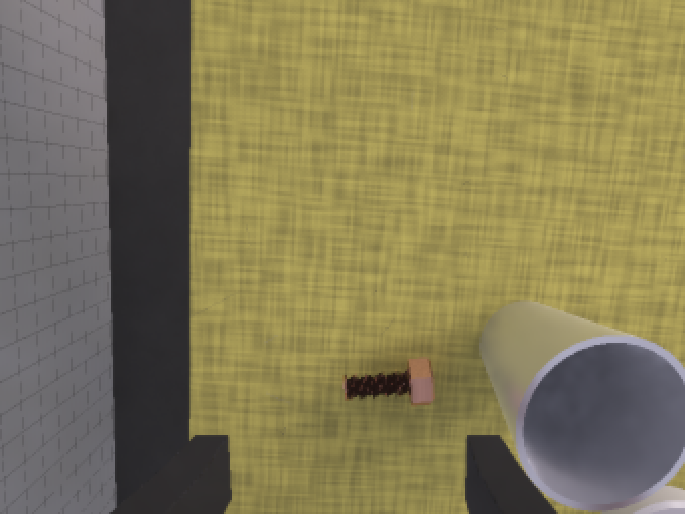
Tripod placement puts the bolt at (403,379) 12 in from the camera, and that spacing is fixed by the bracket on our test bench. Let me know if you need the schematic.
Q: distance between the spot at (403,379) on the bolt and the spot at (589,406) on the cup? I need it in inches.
4
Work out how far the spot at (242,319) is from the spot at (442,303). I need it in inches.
4.7
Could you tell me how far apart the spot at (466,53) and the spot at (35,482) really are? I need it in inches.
31.3
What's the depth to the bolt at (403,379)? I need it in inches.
12
